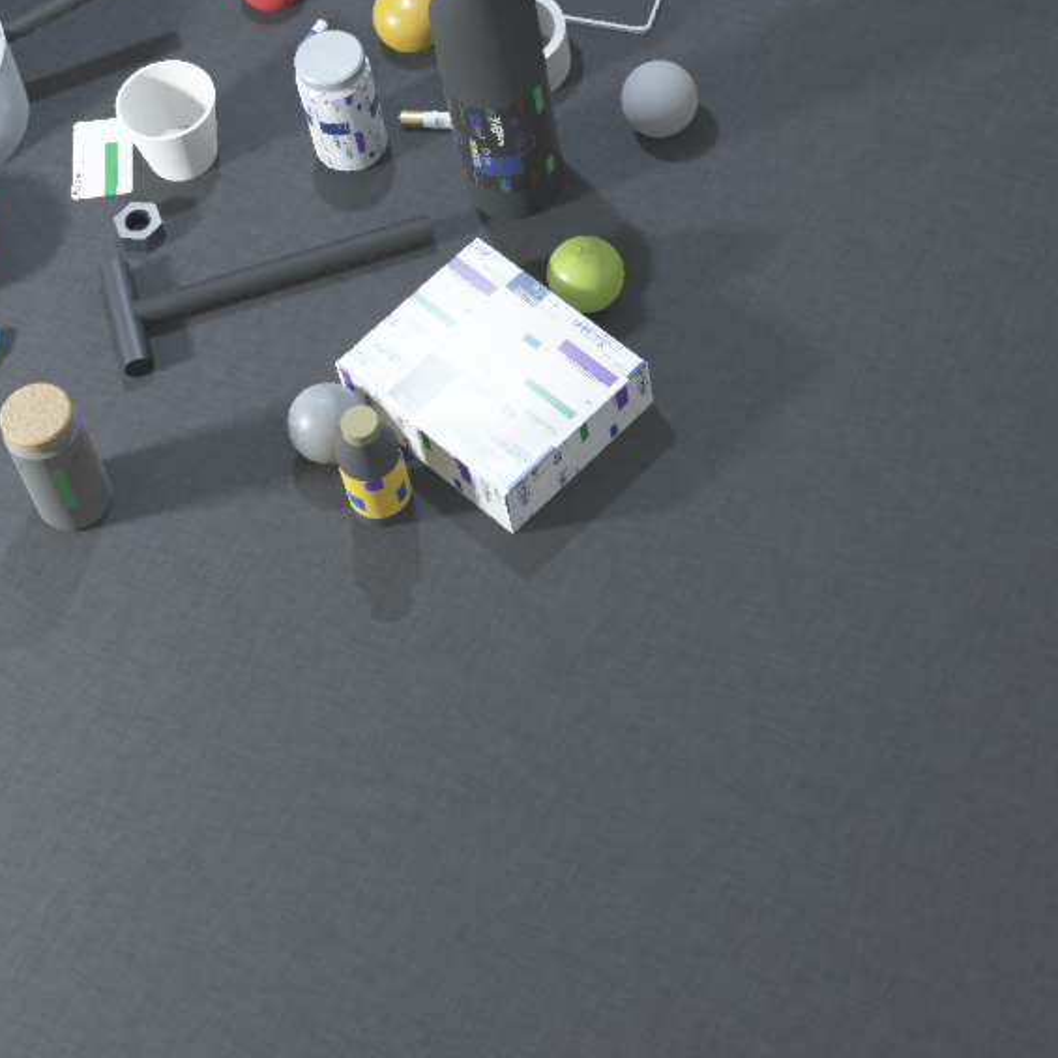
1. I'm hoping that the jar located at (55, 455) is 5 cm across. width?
I'd estimate 6 cm.
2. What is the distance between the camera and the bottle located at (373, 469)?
237 cm.
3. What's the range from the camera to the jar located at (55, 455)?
The depth is 238 cm.
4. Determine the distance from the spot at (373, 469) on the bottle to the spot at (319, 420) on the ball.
Close to 9 cm.
